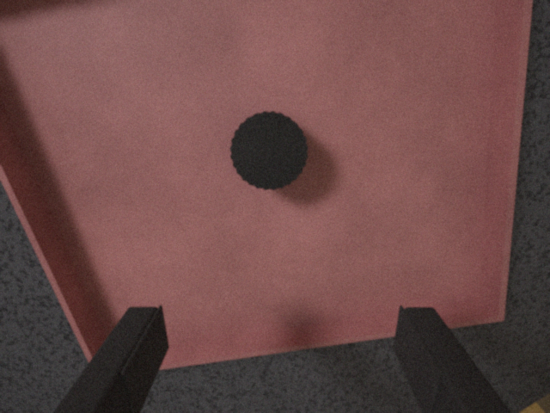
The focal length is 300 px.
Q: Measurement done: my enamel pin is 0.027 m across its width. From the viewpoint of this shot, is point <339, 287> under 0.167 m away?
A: no
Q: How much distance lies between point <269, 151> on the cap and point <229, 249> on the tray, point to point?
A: 0.079 m
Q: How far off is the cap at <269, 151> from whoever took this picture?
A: 0.156 m
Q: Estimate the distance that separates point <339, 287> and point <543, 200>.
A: 0.146 m
